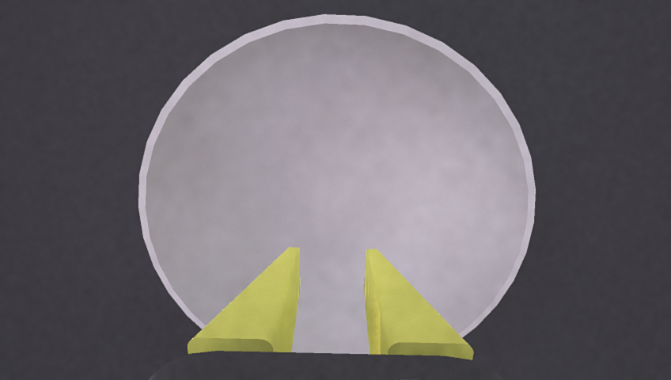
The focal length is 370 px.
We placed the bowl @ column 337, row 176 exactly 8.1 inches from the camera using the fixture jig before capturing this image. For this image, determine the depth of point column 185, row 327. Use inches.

Around 9.8 inches

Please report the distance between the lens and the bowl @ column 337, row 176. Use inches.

8.1 inches

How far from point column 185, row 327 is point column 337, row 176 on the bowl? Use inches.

Around 5.9 inches

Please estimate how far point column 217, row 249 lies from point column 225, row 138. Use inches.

Around 2.3 inches

